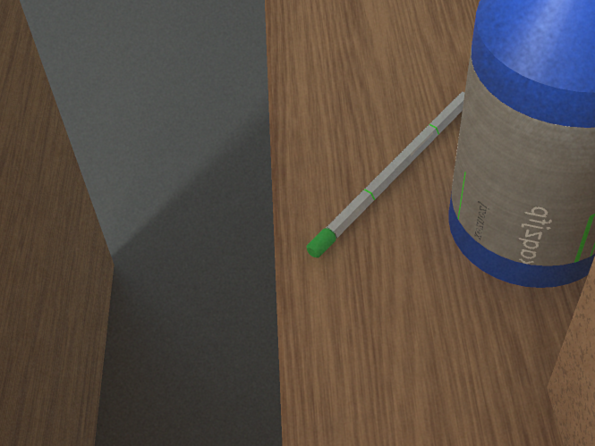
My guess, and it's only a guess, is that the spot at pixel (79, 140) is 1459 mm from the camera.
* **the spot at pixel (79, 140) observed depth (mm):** 1550
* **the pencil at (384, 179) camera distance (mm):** 375
